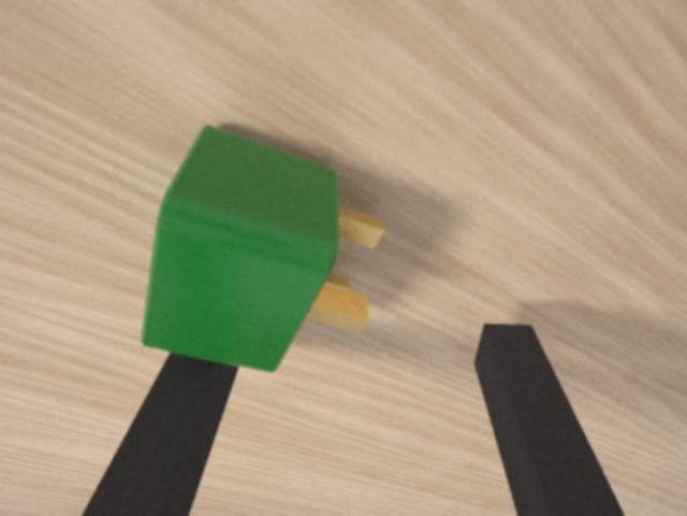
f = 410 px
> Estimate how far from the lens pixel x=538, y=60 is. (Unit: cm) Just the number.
8.3
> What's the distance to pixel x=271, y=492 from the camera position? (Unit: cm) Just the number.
24.7
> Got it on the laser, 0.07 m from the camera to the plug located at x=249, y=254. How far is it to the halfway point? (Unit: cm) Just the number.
3.5
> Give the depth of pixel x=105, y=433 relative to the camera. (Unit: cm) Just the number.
18.6
